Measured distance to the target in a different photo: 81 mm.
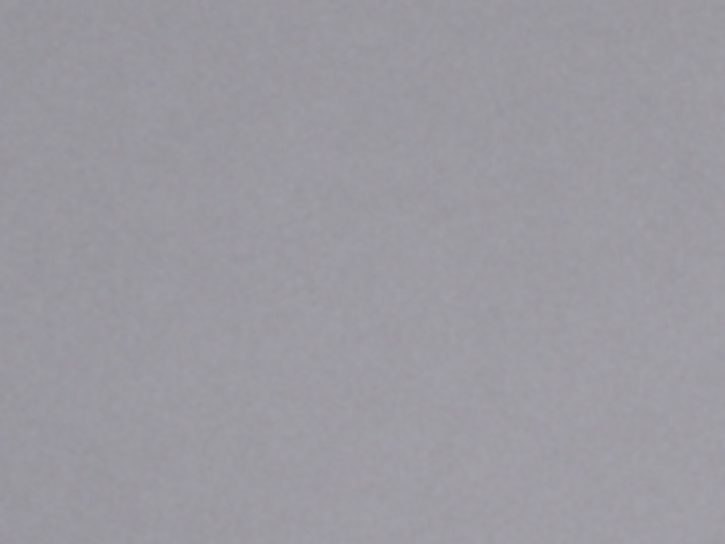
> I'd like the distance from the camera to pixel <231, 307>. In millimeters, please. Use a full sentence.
The camera is separated from pixel <231, 307> by 223 mm.
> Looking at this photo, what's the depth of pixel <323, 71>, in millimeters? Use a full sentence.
The distance from the camera to pixel <323, 71> is 234 mm.
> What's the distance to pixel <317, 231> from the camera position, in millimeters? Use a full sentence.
Relative to the camera, pixel <317, 231> sits at a depth of 227 mm.
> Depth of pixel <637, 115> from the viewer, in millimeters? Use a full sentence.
Pixel <637, 115> is at a depth of 233 mm.
